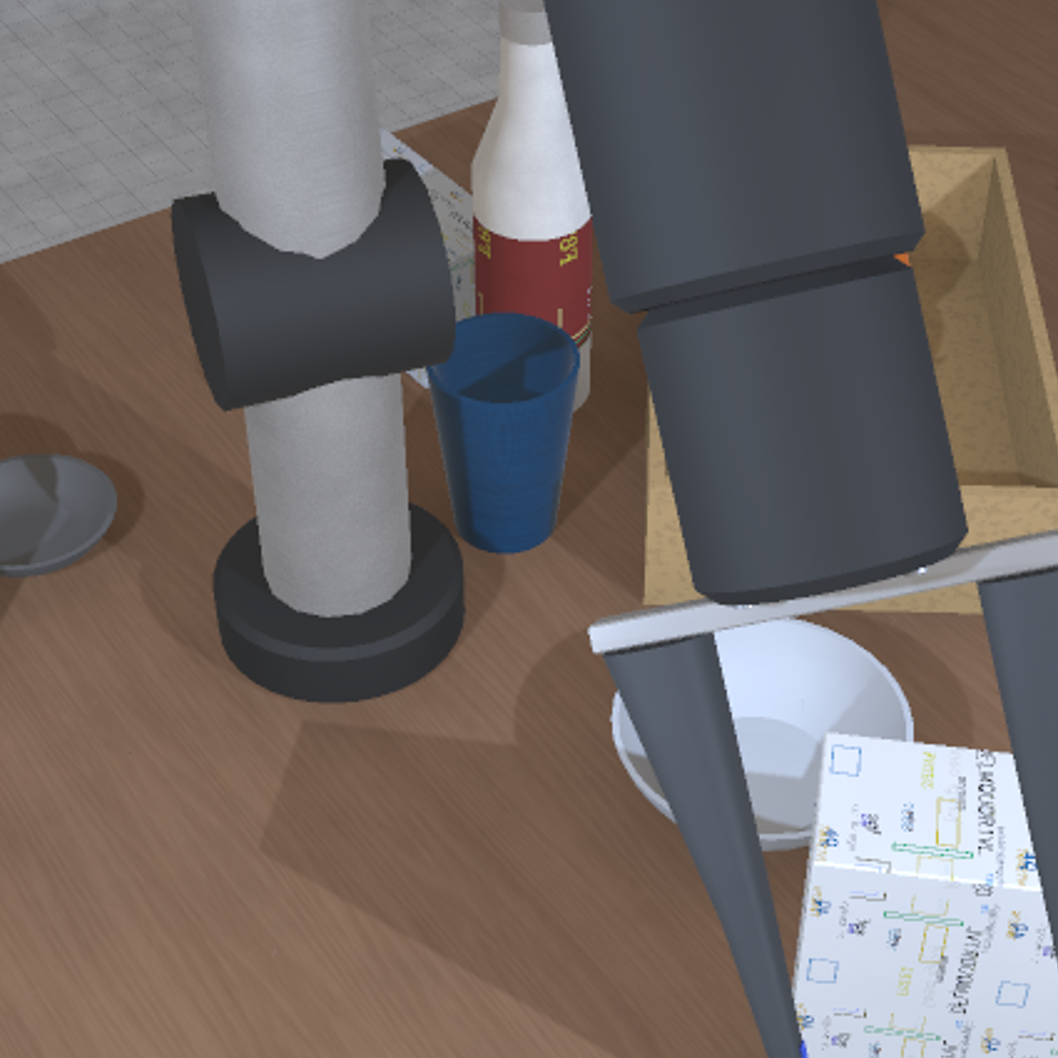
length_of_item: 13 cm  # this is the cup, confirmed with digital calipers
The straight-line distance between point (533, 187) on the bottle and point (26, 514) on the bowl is 33.8 cm.
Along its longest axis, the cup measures 13 cm.
